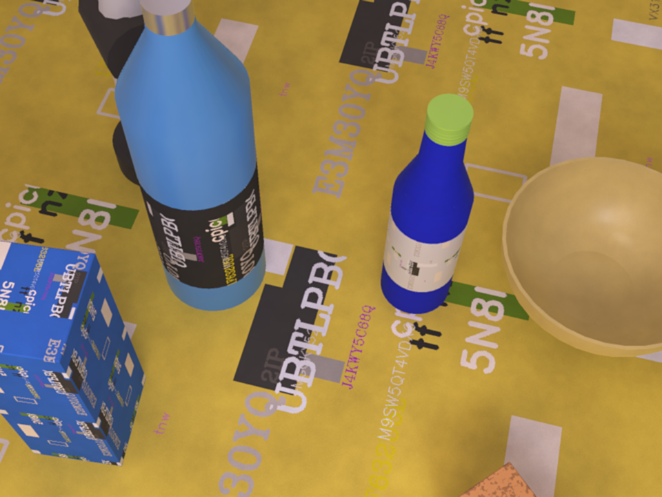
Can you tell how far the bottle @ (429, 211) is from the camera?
0.629 m
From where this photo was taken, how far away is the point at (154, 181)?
0.602 m
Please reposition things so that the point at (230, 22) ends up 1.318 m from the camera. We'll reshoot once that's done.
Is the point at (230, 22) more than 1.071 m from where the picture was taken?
No
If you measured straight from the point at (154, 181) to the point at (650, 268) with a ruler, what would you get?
0.438 m
